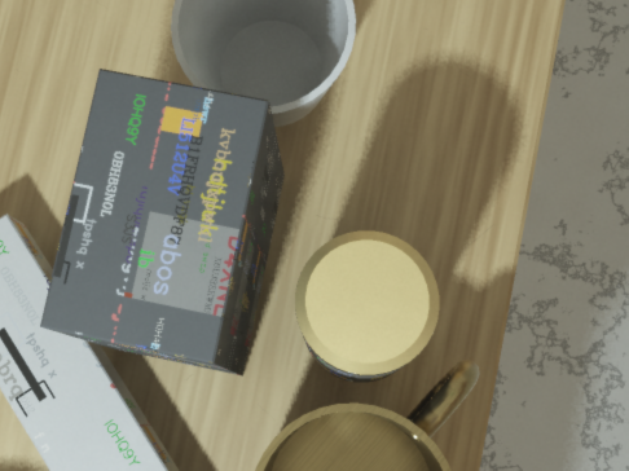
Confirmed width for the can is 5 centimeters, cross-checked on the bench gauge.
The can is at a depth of 48 centimeters.
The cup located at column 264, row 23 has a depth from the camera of 63 centimeters.
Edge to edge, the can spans 5 centimeters.
